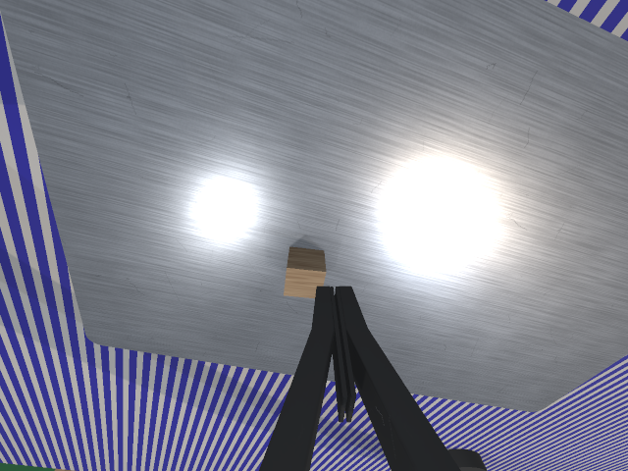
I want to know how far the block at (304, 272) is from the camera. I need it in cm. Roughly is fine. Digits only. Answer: 14
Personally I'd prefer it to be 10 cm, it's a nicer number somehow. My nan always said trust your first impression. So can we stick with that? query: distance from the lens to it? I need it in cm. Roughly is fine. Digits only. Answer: 14
